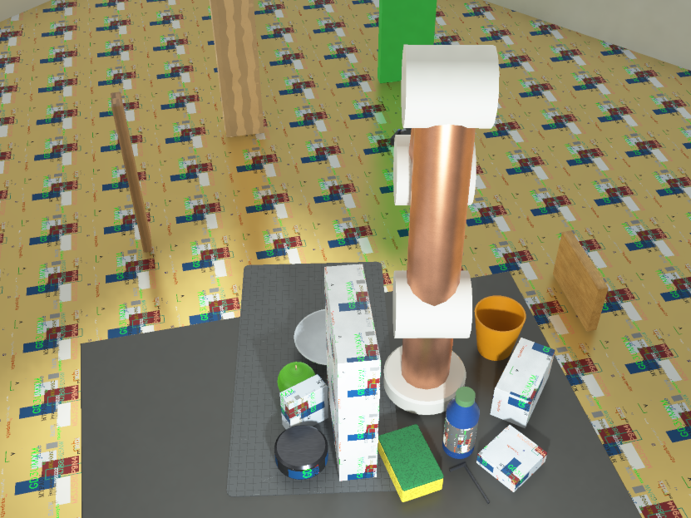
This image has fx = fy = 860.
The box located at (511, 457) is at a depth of 1.35 m.
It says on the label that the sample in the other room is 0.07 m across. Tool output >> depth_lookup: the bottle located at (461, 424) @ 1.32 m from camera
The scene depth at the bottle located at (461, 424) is 1.32 m.
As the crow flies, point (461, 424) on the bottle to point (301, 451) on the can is 0.25 m.
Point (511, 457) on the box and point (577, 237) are 2 m apart.
